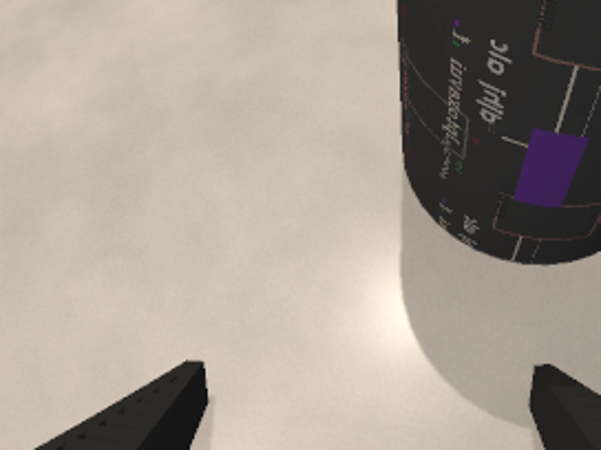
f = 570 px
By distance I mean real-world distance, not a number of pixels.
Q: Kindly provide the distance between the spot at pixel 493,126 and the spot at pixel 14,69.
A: 0.201 m
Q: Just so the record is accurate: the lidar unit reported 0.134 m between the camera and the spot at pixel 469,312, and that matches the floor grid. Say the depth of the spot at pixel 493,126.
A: 0.095 m
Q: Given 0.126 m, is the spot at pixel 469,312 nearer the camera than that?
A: nope
